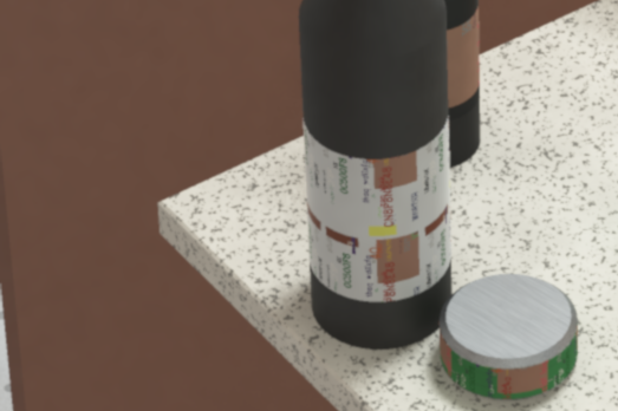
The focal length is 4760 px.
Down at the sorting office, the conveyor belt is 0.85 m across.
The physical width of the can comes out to 0.08 m.
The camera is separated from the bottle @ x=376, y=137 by 2.84 m.
